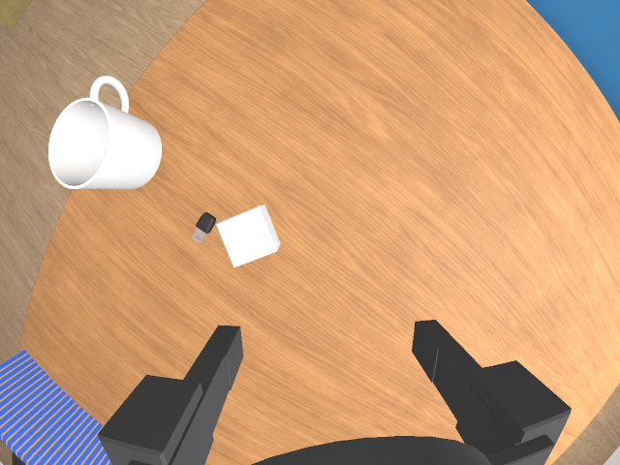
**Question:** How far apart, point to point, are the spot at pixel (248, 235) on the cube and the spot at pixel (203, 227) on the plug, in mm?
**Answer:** 65 mm

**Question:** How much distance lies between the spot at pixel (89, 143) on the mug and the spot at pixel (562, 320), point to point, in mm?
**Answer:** 710 mm

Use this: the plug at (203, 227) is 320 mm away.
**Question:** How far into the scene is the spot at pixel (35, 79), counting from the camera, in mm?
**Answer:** 1083 mm

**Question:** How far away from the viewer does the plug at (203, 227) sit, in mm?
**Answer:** 320 mm

